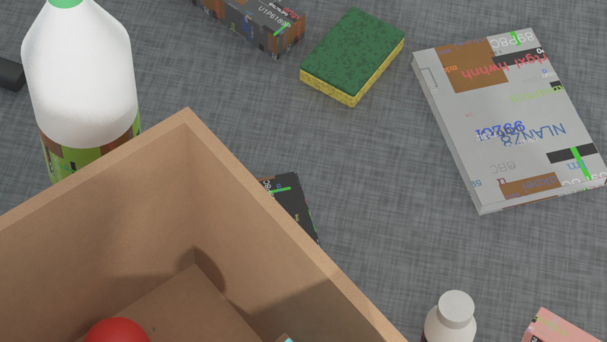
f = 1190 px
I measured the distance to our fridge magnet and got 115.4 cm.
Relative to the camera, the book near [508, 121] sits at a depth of 121 cm.
